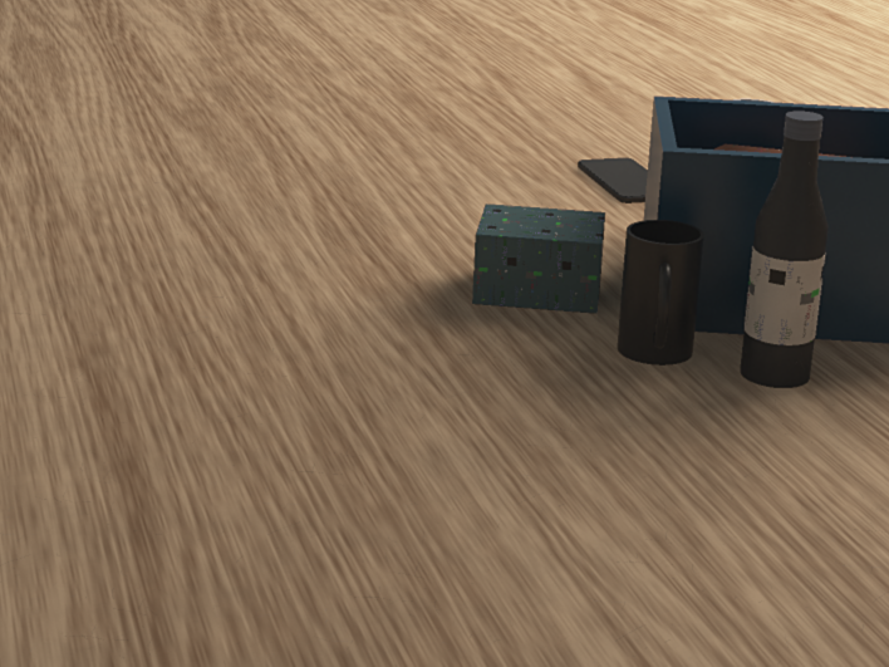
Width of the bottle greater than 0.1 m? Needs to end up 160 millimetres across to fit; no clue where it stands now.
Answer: No.
